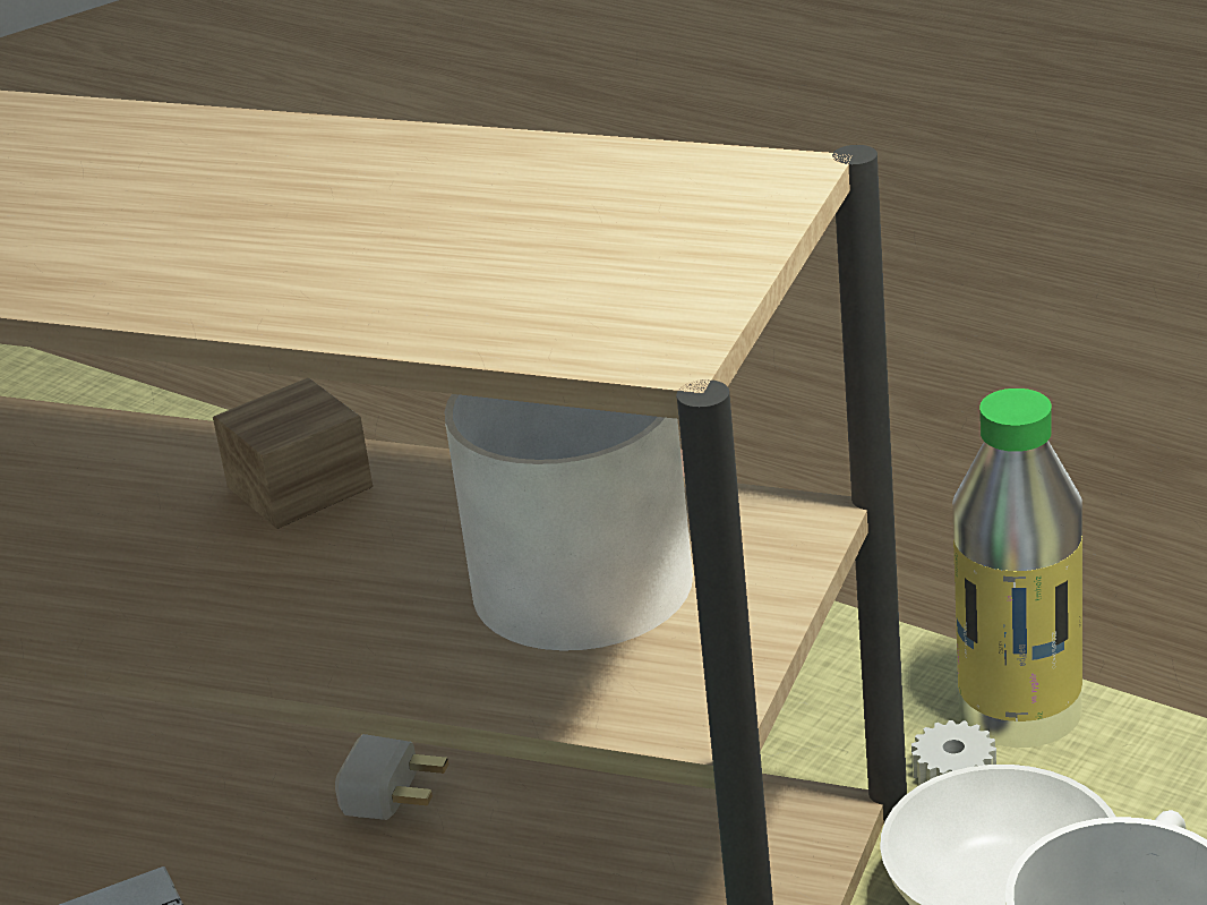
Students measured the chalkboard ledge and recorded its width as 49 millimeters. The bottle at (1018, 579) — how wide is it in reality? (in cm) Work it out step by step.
Depth ≈ 109.5 cm
Edge pixels: (955, 568), (1081, 568)
Span in pixels = 1081 − 955 = 126 px
Focal length ≈ 2530 px
Physical span = depth × span in pixels / focal length = 109.5 × 126 / 2530 = 5.5 cm
